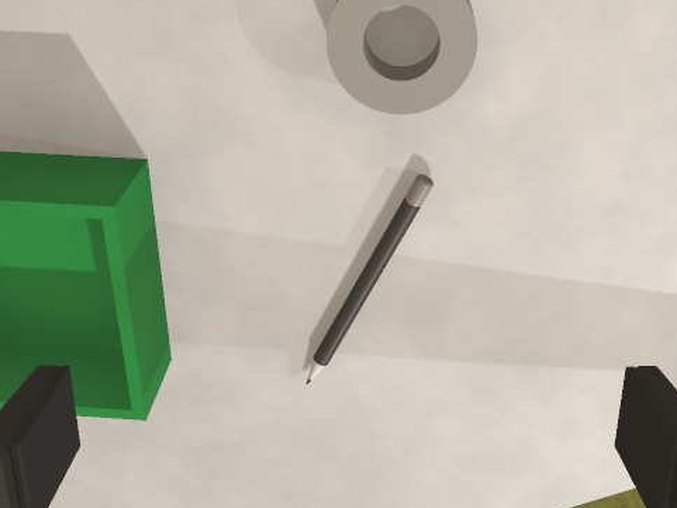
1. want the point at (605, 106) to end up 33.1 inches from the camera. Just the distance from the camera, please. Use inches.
13.5 inches.
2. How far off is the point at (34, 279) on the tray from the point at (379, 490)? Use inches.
9.4 inches.
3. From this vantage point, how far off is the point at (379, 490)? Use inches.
19.2 inches.
